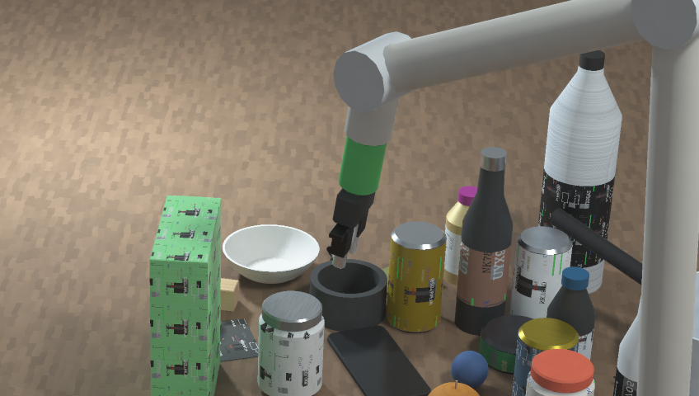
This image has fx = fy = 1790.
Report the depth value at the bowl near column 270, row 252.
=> About 2.3 metres.
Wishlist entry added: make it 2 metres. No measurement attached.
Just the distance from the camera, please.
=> About 2.3 metres.
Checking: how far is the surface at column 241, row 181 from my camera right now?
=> About 2.5 metres.
